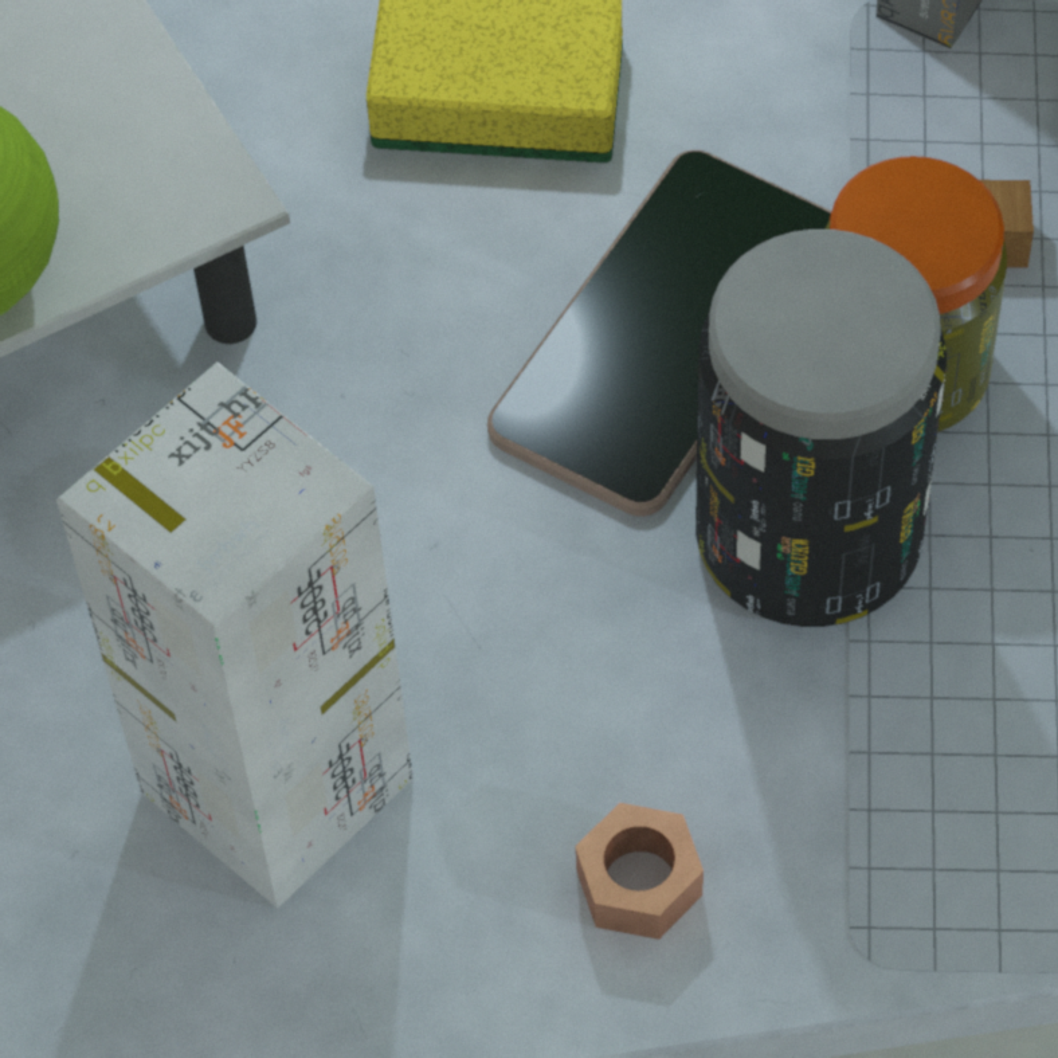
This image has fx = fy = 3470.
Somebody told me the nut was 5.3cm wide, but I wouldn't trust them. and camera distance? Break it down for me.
True size ~ 4.0 cm
Edge pixels: (583, 890), (696, 852)
Size in the image = sqrt((696 - 583)**2 + (890 - 852)**2) = 119 px
Distance = focal length * true size / size in the image = 3470 * 4.0 / 119 = 116.6 cm
